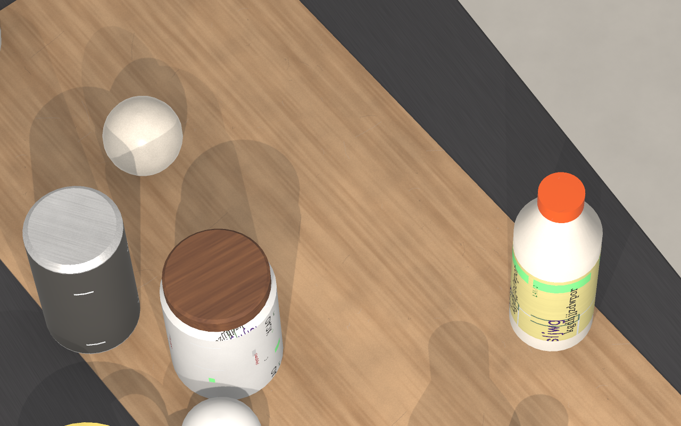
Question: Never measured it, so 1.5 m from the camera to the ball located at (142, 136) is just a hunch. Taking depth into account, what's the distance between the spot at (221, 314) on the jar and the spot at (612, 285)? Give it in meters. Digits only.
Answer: 0.3

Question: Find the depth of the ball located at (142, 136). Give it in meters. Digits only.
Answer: 1.8

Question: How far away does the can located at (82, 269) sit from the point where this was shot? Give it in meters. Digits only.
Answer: 1.7

